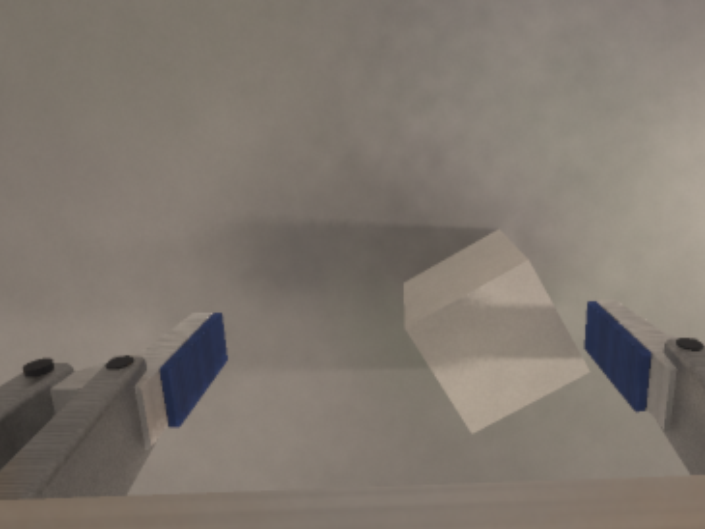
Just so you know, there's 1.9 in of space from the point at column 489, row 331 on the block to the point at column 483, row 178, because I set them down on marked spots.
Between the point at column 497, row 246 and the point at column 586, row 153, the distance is 1.6 in.
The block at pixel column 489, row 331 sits 4.5 in from the camera.
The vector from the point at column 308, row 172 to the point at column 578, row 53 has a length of 3.4 in.
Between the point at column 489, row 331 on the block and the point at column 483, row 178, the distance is 1.9 in.
